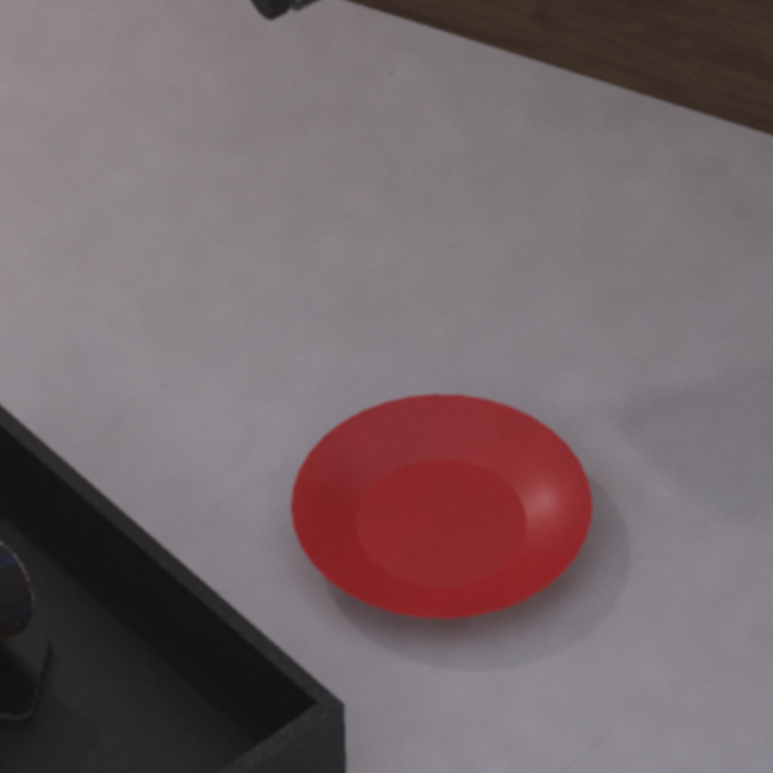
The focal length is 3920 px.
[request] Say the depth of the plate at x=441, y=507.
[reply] 2.58 meters
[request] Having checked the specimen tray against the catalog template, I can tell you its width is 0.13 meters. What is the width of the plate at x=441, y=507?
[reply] 0.19 meters
